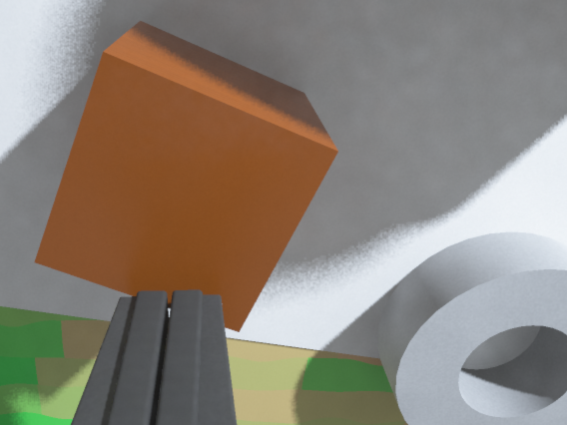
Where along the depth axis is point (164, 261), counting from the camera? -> 98 millimeters.
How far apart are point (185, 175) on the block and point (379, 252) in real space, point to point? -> 77 millimeters.
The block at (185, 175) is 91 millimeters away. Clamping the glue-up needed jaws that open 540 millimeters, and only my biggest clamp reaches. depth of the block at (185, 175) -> 91 millimeters.
